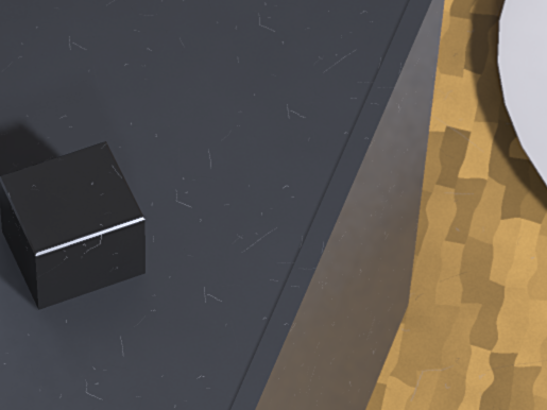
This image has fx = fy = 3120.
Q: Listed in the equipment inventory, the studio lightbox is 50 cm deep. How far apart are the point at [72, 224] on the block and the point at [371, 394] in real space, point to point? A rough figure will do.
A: About 27 cm.
